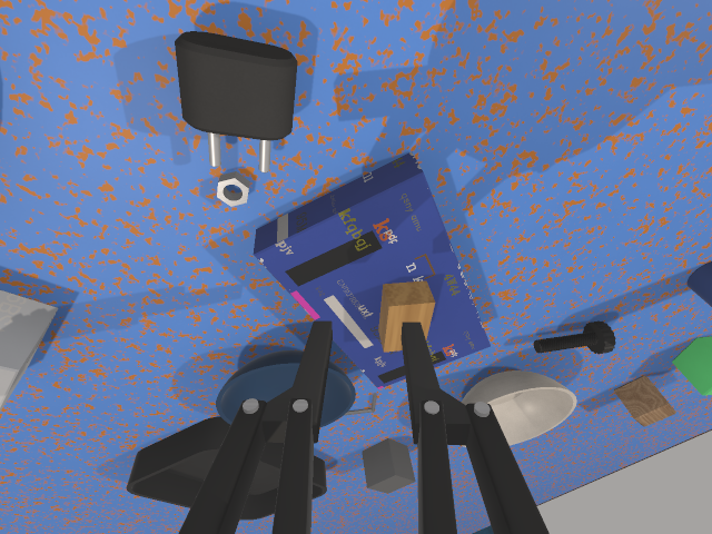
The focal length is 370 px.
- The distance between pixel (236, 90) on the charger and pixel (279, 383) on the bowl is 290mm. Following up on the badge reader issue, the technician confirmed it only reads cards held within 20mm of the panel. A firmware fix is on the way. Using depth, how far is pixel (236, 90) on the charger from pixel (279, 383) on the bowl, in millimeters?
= 290
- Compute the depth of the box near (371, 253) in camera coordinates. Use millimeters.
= 248
